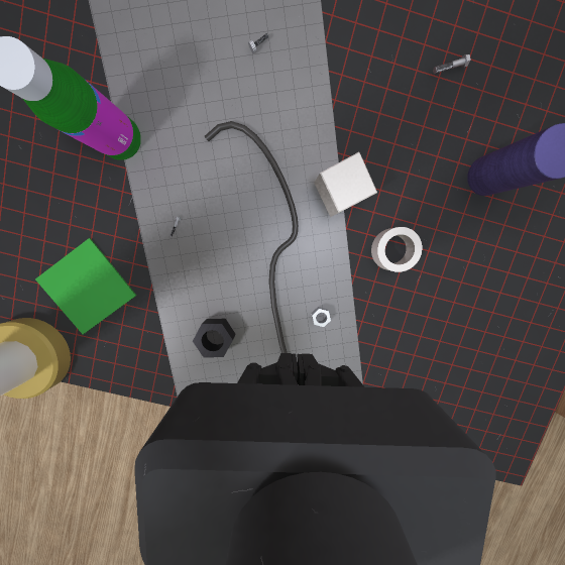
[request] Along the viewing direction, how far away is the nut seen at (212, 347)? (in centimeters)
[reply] 29.5 cm or so.
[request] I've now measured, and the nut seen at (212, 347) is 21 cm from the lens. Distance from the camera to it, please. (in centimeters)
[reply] The stated value is 21 cm.
